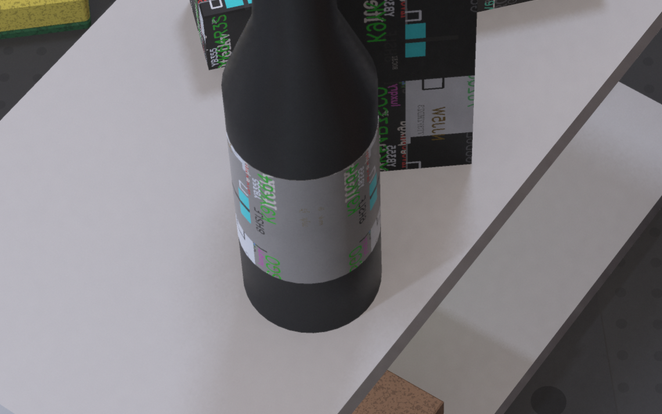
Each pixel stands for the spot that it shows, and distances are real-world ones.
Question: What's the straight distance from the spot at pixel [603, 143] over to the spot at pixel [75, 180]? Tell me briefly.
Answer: Just about 35.4cm.

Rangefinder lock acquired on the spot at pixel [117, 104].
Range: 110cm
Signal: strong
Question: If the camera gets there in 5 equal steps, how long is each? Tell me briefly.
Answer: Going by the figure you gave, it's 22cm.

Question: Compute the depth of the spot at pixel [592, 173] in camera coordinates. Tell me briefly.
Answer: Depth: 130.8cm.

